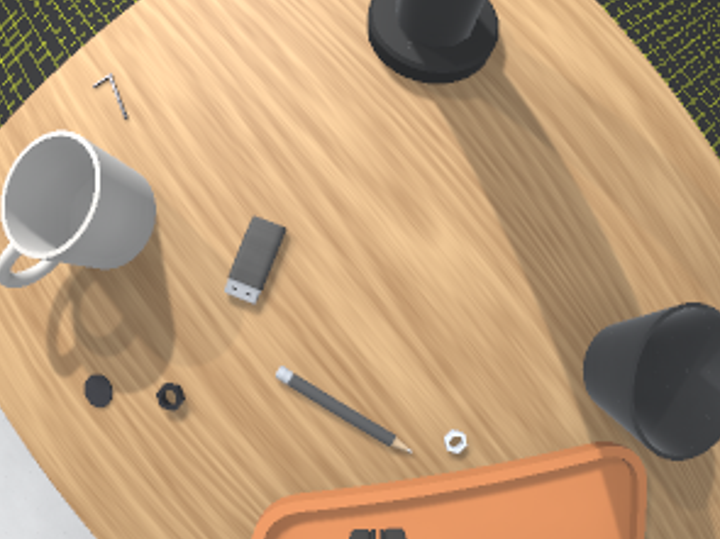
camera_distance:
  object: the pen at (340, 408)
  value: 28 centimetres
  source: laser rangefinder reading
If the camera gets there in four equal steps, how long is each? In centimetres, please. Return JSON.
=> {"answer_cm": 7}
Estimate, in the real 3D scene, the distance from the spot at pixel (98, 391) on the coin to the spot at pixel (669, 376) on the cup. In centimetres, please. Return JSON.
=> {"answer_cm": 38.9}
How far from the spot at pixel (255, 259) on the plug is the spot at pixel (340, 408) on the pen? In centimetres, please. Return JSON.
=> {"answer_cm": 10.3}
